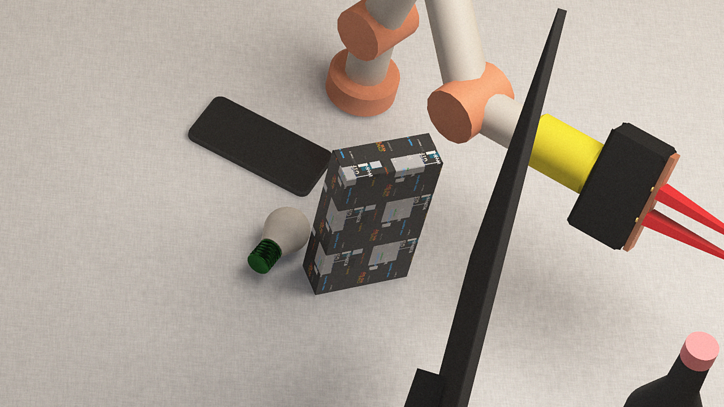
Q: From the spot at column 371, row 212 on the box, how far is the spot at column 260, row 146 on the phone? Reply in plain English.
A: A string stretched from the spot at column 371, row 212 on the box to the spot at column 260, row 146 on the phone would measure 23 centimeters.
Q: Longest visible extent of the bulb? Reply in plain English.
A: The span of the bulb along its longest direction is 7 centimeters.
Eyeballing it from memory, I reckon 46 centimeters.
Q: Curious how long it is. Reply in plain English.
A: Along its longest axis, the bulb measures 7 centimeters.
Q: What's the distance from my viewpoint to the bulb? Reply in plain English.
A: The range from the camera to the bulb is 227 centimeters.
